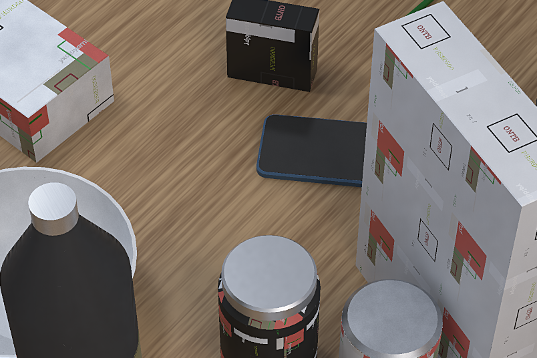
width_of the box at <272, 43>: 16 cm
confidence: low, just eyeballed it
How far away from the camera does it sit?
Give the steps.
Actual size ~ 8.3 cm
Edges: (226, 35), (317, 50)
Apparent size = sqrt((317 - 226)**2 + (50 - 35)**2) = 92 px
Focal length ~ 1530 px
Distance = focal length * actual size / apparent size = 1530 * 8.3 / 92 = 138.0 cm
